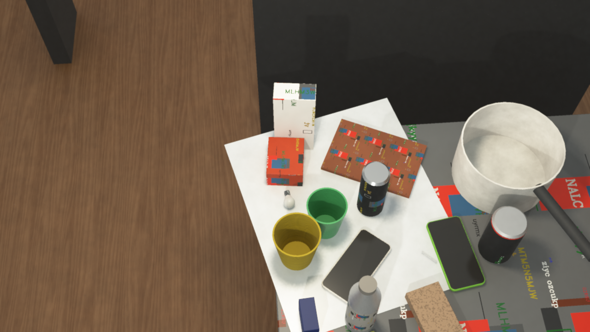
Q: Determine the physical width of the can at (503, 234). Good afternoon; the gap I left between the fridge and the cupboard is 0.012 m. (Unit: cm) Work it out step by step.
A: Distance ≈ 132.1 cm
Endpoints: (486, 226), (518, 243)
Span in pixels = sqrt((518 - 486)^2 + (243 - 226)^2) = 36 px
Focal length ≈ 730 px
Physical span = distance * span in pixels / focal length = 132.1 * 36 / 730 = 6.5 cm
